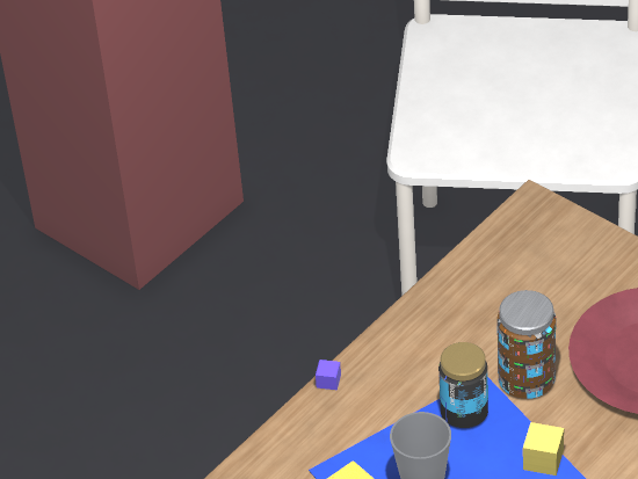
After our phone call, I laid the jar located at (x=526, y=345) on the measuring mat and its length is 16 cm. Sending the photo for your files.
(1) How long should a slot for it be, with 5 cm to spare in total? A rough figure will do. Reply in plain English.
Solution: Going by the figure you gave, it's 21 cm.
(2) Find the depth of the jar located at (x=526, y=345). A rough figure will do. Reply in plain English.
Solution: 362 cm from the camera.
